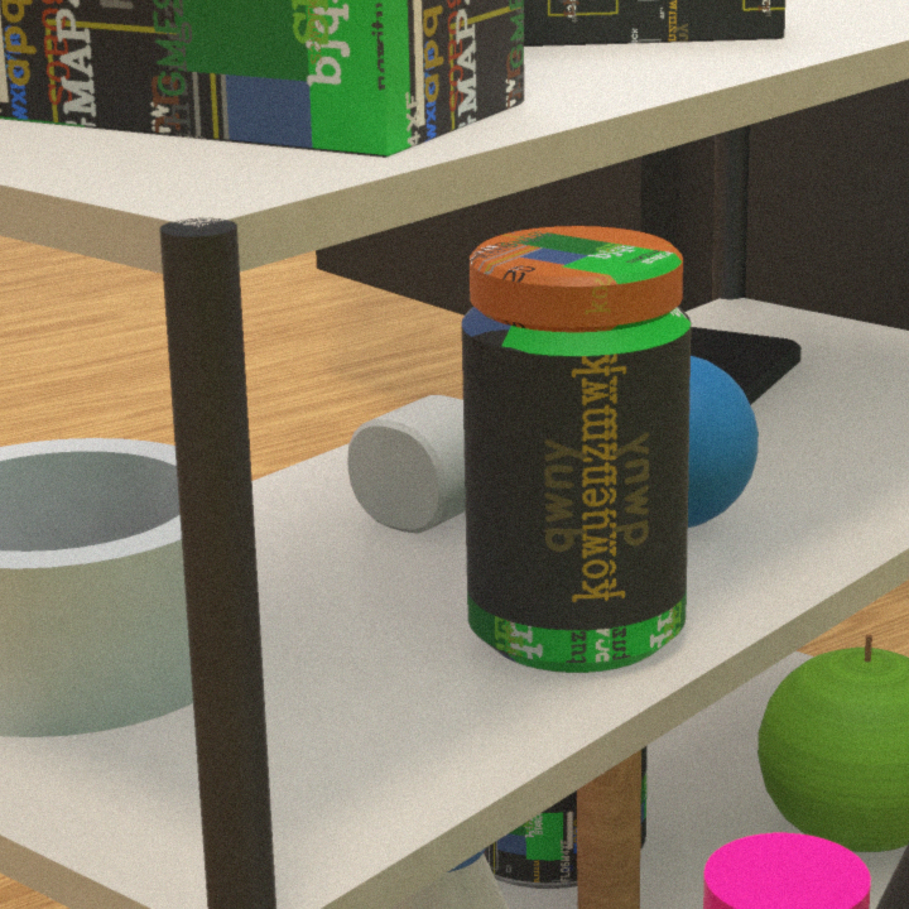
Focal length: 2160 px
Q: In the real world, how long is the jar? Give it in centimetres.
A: 12.4 centimetres
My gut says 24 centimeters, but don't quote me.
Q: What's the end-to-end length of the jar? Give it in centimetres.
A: 12.4 centimetres
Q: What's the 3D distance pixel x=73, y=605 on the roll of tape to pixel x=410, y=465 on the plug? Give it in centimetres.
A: 15.6 centimetres
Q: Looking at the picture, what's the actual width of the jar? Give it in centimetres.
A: 6.1 centimetres
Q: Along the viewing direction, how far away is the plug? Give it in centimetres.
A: 68.5 centimetres
